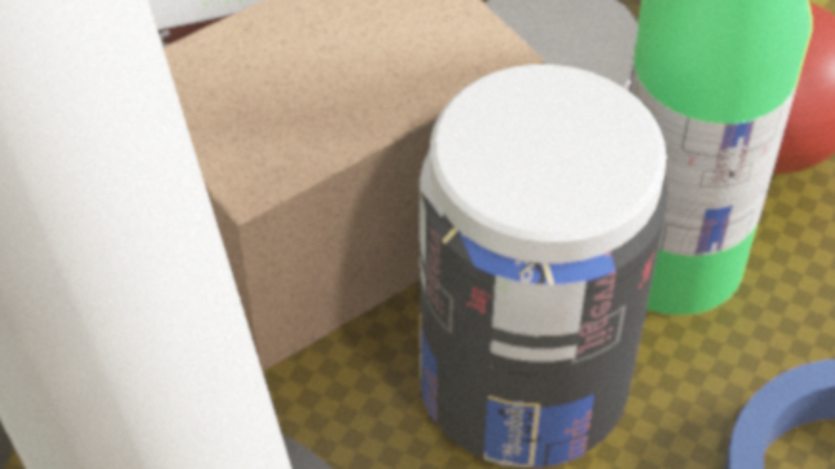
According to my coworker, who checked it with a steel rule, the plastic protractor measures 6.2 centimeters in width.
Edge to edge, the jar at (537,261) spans 7.9 centimeters.
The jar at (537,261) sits 49.5 centimeters from the camera.
